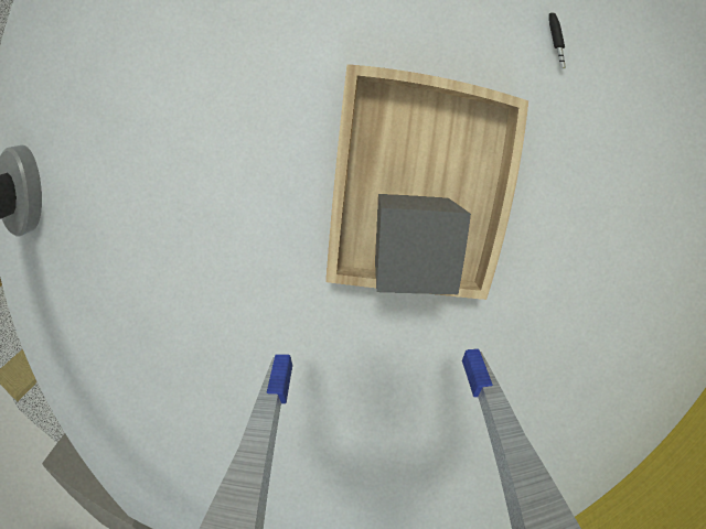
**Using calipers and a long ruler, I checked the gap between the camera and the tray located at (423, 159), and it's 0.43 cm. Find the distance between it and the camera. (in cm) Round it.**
That 0.43 cm doesn't fit this picture. I'd estimate 15 cm.

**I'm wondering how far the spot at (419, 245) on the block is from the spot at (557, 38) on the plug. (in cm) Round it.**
16 cm

